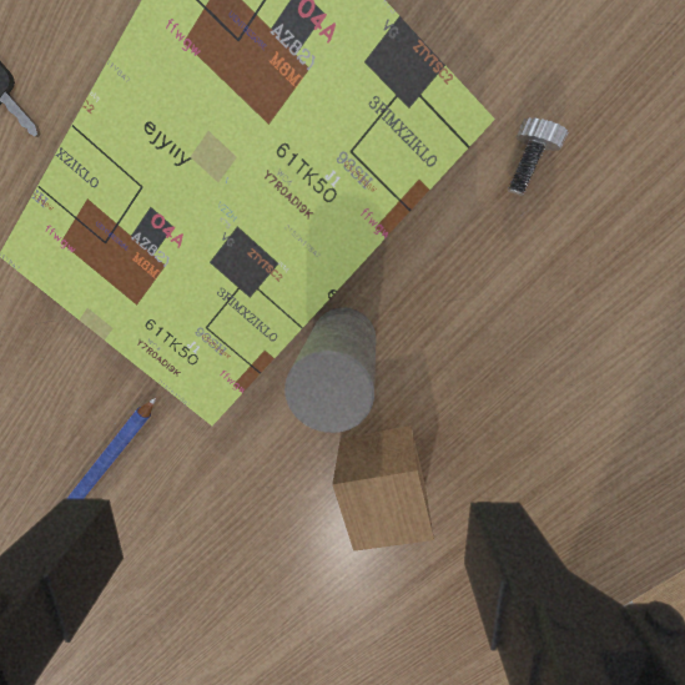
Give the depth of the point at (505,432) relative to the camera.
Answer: 0.229 m
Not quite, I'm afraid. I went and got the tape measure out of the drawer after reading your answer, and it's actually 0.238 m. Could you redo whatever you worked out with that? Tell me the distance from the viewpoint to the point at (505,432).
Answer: 0.238 m
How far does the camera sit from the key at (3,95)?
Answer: 0.201 m
